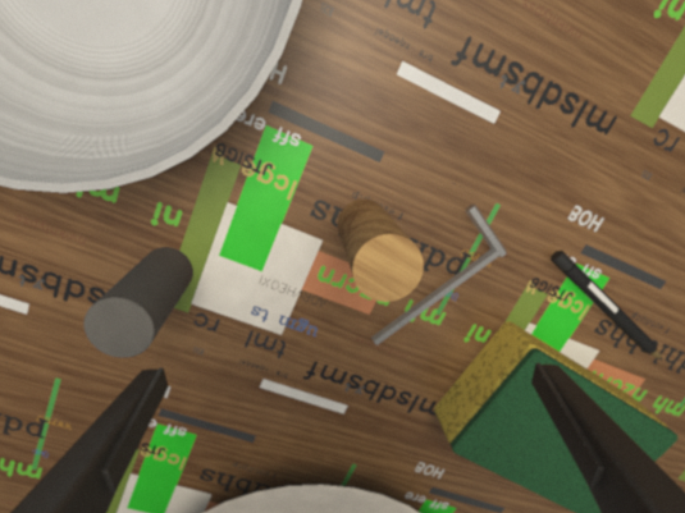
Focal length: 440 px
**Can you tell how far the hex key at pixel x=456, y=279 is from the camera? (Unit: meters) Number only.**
0.239

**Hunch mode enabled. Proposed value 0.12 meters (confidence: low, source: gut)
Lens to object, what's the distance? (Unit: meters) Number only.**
0.239

